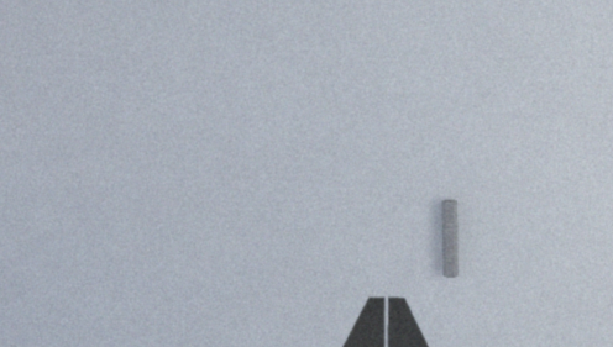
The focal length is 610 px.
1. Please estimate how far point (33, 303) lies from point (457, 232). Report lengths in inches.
10.2 in
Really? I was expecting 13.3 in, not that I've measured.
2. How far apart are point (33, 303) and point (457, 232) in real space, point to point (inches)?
10.2 in
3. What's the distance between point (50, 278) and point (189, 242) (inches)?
3.7 in
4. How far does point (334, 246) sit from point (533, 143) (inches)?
4.7 in
